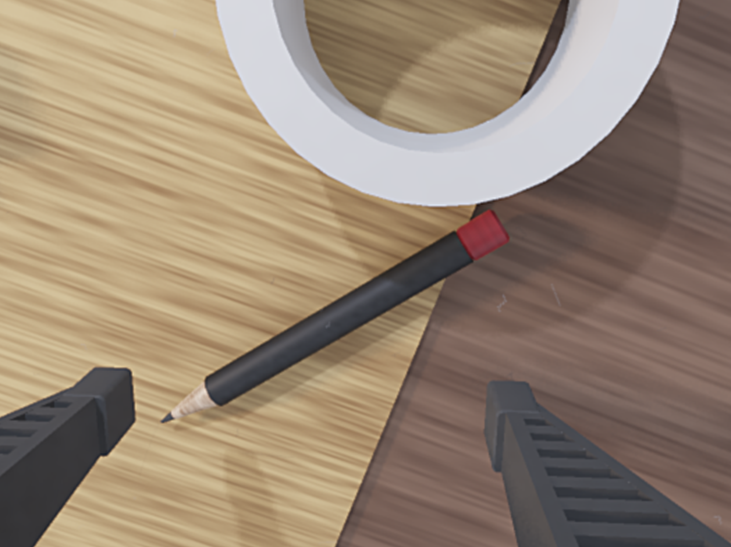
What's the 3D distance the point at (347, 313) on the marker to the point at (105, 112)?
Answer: 9.7 centimetres
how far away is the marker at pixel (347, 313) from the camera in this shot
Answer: 20.1 centimetres
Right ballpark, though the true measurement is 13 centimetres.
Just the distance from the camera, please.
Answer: 13 centimetres
